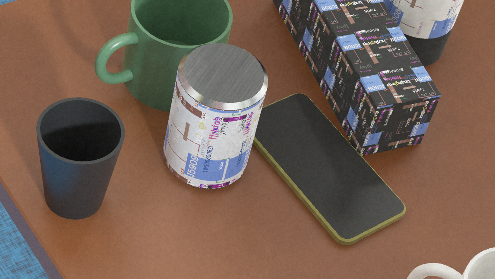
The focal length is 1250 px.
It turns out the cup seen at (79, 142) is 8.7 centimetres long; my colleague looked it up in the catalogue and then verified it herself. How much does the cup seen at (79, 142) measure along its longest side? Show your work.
Physical size = 8.7 cm (from the question)
There's nothing to calculate: the length is 8.7 cm.
